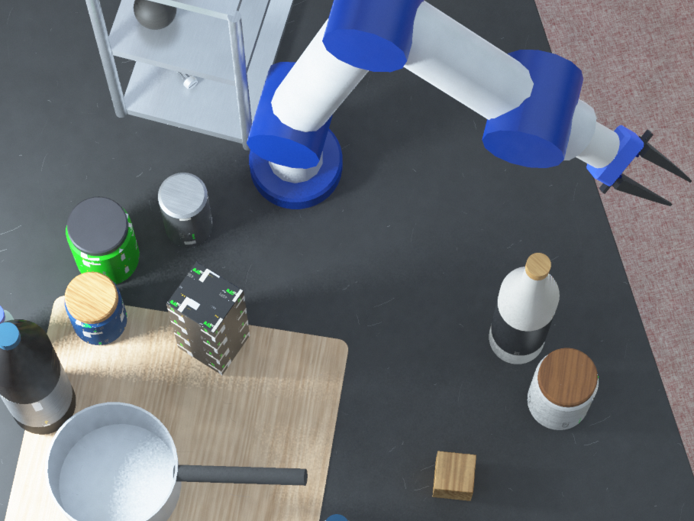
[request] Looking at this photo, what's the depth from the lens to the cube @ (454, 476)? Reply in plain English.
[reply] Close to 2.51 metres.
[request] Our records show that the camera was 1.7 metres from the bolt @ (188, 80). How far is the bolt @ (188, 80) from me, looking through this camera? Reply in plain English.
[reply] Based on your figure, 1.7 metres.
